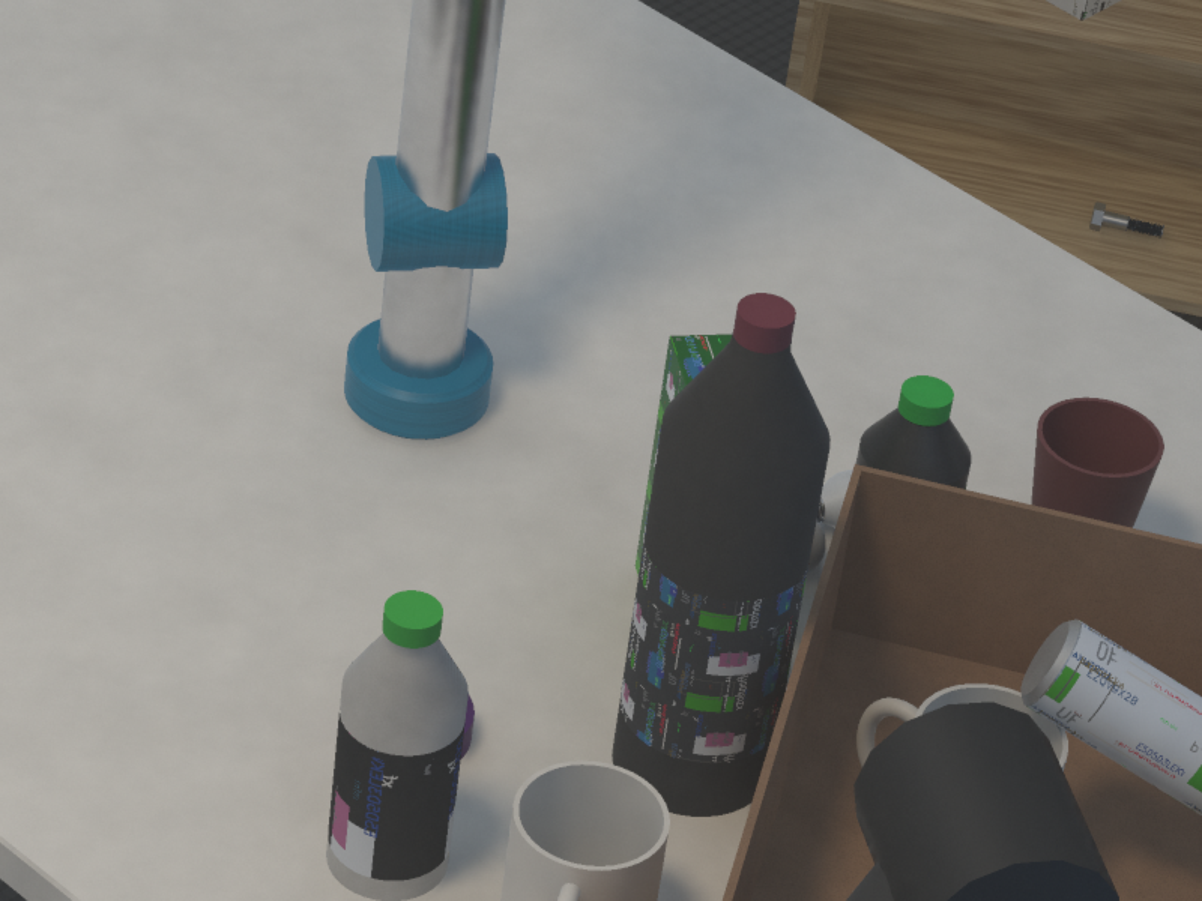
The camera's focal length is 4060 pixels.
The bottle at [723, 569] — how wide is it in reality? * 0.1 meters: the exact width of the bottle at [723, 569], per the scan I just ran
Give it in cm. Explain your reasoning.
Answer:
Real span: about 10.0 cm (from the question)
So the width is 10.0 cm.
